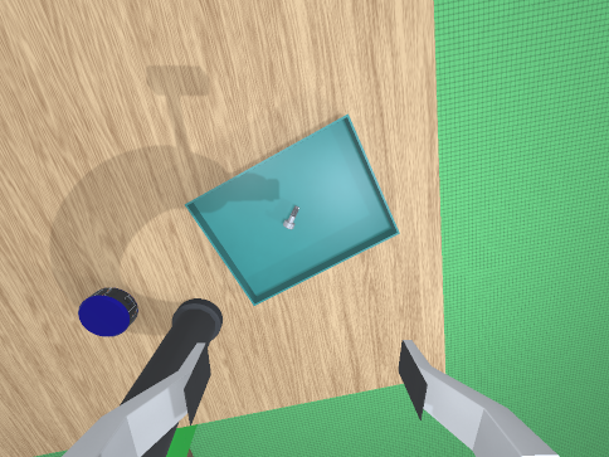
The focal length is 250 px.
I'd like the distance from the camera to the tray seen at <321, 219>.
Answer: about 446 mm
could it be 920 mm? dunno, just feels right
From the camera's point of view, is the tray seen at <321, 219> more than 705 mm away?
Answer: no
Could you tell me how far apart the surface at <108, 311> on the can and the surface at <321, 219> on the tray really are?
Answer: about 401 mm
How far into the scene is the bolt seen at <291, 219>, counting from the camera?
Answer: about 428 mm
